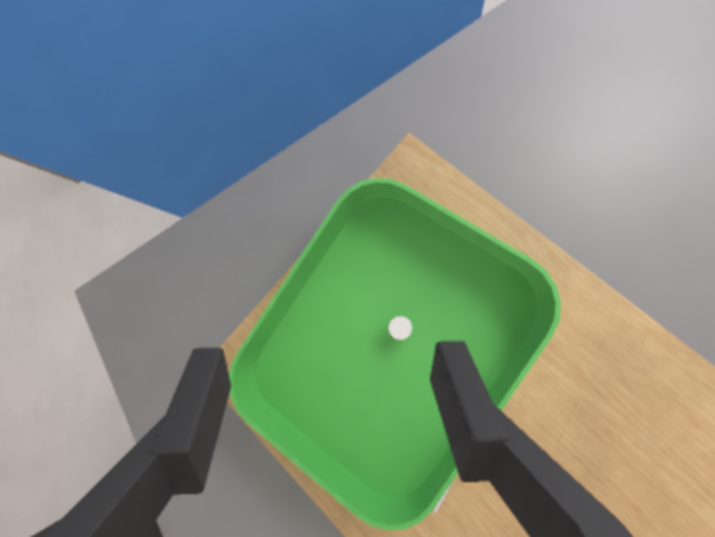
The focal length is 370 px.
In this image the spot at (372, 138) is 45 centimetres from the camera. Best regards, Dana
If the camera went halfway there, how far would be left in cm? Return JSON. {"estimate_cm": 22.5}
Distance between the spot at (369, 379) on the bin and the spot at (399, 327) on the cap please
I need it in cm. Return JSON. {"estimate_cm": 7.4}
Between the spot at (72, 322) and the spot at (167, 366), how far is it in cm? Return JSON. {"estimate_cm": 151.2}
